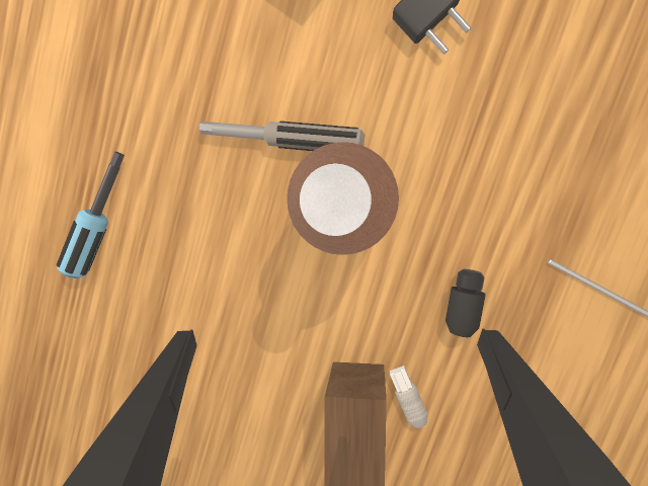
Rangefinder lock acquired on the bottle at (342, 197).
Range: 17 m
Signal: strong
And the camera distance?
I think there's been a mix-up: it looks like 17.1 cm, not 17 m.
